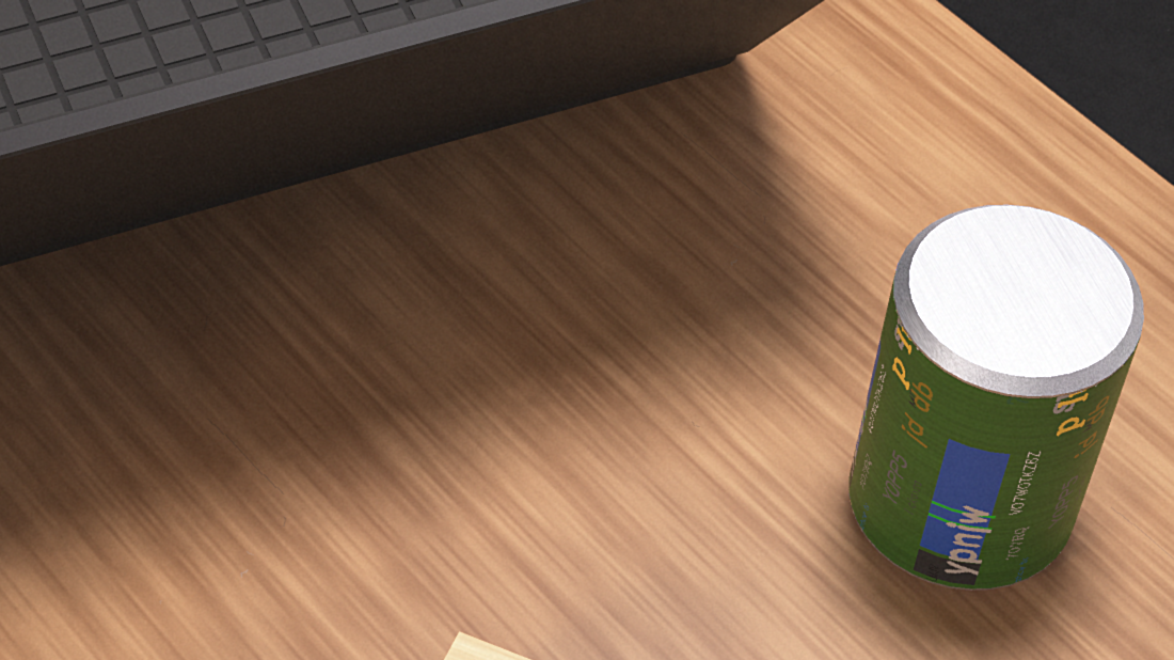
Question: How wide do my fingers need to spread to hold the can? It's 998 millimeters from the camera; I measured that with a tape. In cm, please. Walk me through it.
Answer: Depth = 99.8 cm, as given
Opposite edges: (873, 368), (1108, 427)
Size in pixels = √((1108 - 873)² + (427 - 368)²) = 242 px
Focal length ≈ 2650 px
Actual size = depth · size in pixels / focal length = 99.8 · 242 / 2650 = 9.1 cm
